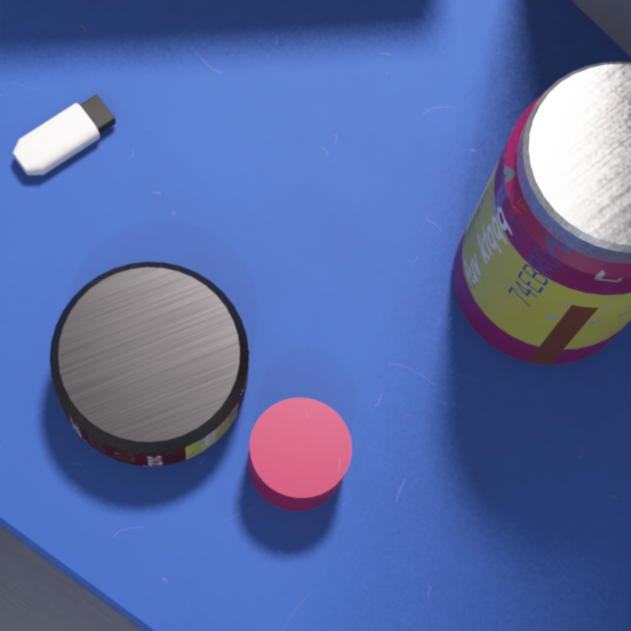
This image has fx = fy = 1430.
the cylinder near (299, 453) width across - 42 millimetres
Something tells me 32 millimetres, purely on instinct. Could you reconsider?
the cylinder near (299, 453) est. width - 42 millimetres
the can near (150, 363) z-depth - 606 millimetres
